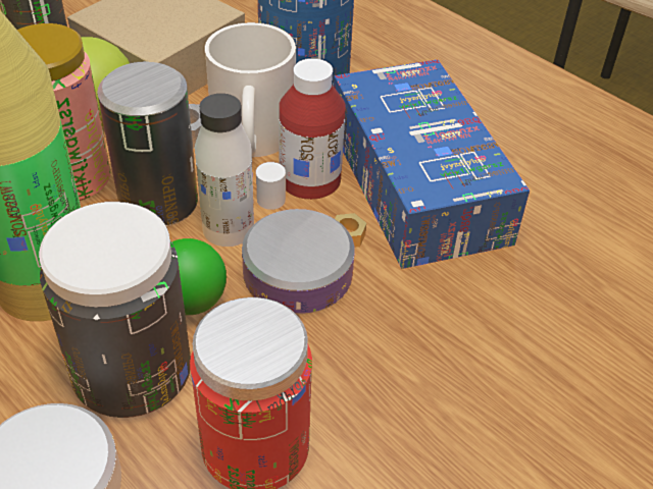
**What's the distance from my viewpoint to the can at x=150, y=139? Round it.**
roughly 63cm

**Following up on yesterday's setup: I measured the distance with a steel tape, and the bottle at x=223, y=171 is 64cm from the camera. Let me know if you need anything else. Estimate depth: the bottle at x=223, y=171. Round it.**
64cm

